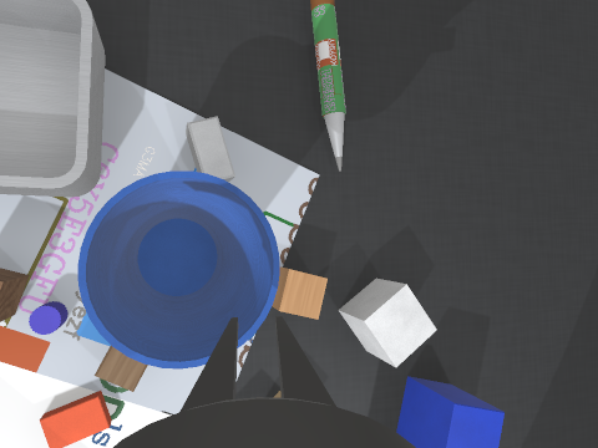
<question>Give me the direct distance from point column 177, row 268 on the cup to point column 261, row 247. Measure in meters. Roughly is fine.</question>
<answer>0.1 metres</answer>
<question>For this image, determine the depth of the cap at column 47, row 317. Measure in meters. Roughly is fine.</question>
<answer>0.22 metres</answer>
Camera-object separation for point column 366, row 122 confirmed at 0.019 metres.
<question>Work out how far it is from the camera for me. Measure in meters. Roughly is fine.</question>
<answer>Roughly 0.32 metres. The 0.019 metres figure must have the wrong number or unit.</answer>
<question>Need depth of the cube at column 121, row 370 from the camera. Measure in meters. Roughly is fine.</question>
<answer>0.23 metres</answer>
